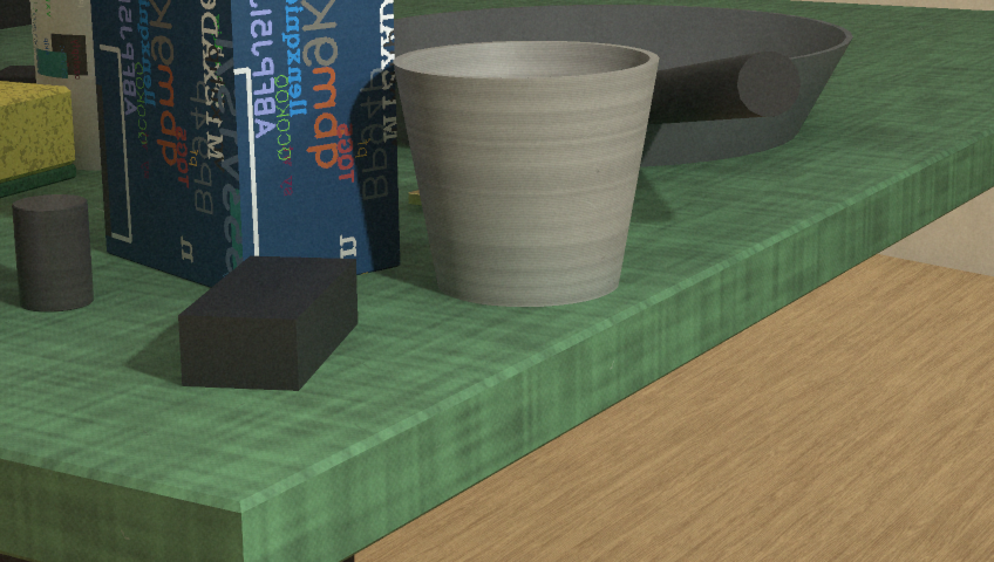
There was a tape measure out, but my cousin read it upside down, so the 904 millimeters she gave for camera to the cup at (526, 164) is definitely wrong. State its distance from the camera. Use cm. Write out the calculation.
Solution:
Actual size ≈ 7.2 cm
Endpoints: (415, 173), (638, 173)
Size in the image = 638 − 415 = 223 px
Focal length ≈ 1990 px
Depth = focal length × actual size ÷ size in the image = 1990 × 7.2 ÷ 223 = 64.3 cm
